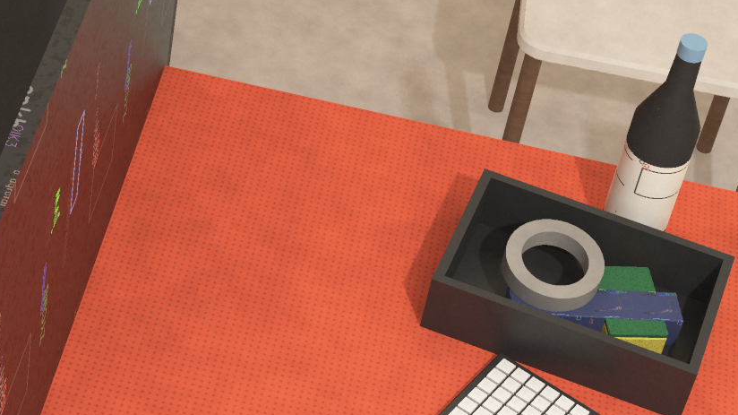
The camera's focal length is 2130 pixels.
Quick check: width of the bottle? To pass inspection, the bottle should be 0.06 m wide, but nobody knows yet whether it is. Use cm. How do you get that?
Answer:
Depth ≈ 236.4 cm
Edge pixels: (633, 117), (697, 138)
Span in the image = √((697 - 633)² + (138 - 117)²) = 67 px
Real span = depth · span in the image / focal length = 236.4 · 67 / 2130 = 7.4 cm
